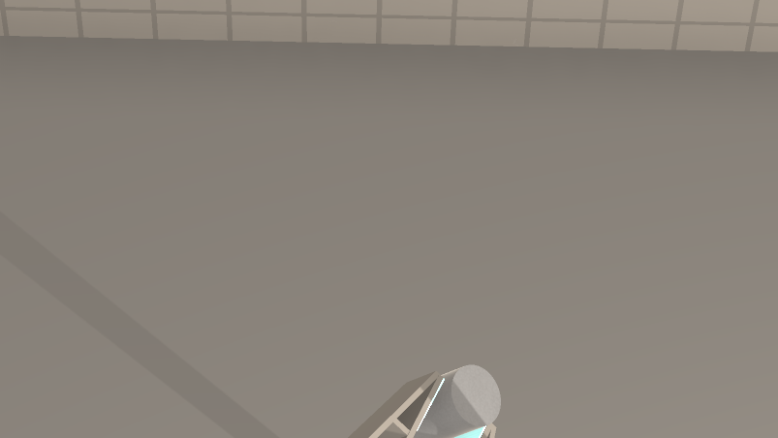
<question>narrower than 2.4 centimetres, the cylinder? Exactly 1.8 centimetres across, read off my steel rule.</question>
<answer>yes</answer>
